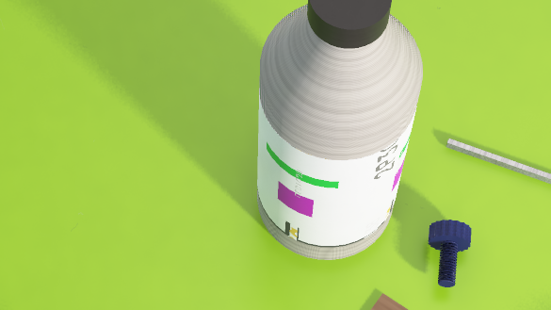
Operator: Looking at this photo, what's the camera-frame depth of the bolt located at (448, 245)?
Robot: 641 millimeters
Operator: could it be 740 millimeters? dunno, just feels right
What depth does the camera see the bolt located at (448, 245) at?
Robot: 641 millimeters
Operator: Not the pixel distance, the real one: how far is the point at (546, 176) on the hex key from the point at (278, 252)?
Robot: 131 millimeters
